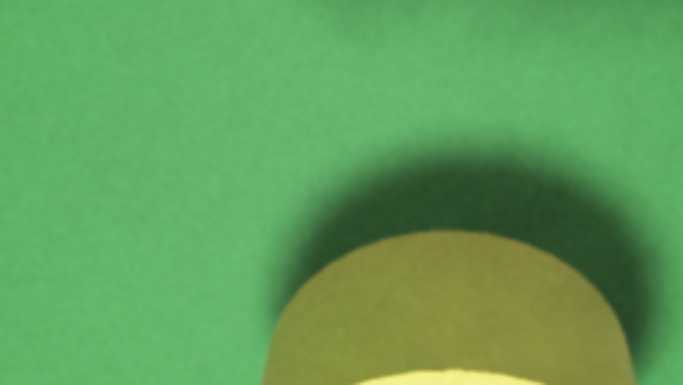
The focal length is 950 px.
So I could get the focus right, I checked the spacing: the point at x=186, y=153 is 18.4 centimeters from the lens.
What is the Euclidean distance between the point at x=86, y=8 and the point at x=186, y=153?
Roughly 3.2 centimeters.

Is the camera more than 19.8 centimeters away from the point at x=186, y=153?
Nope.

